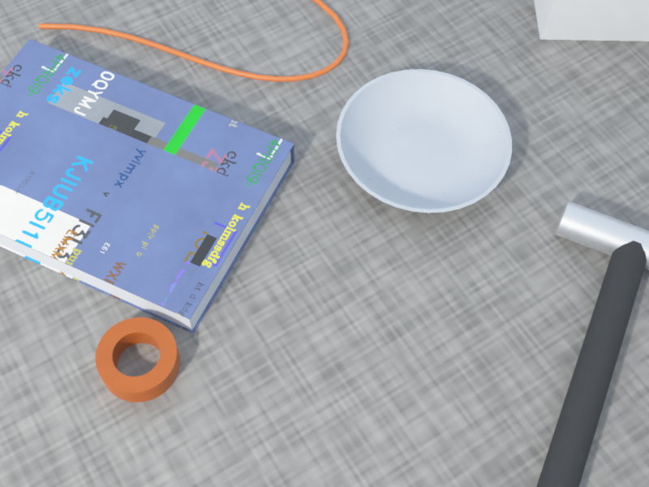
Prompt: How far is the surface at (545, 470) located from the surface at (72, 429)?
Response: 12.2 inches

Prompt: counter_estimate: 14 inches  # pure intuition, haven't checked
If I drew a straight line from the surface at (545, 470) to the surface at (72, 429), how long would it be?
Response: 12.2 inches

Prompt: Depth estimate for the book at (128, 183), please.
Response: 25.8 inches

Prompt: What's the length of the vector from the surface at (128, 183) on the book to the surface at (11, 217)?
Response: 3.4 inches

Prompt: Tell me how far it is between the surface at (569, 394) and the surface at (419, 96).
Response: 10.6 inches

